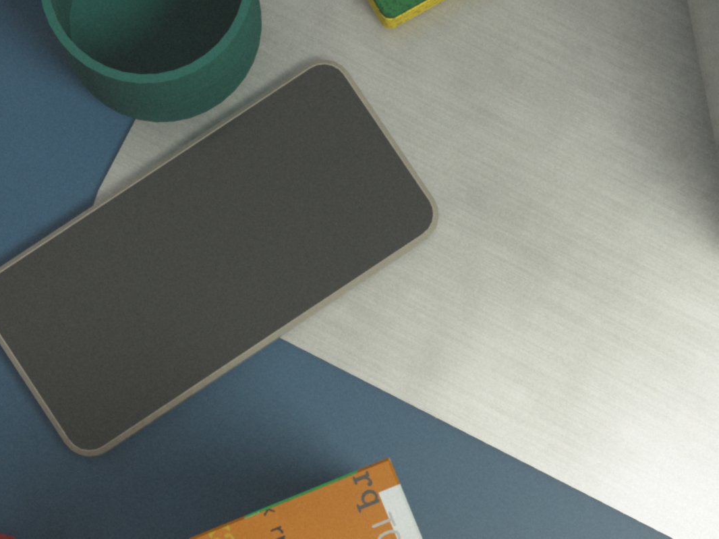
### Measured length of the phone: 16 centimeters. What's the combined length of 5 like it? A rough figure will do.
80 centimeters

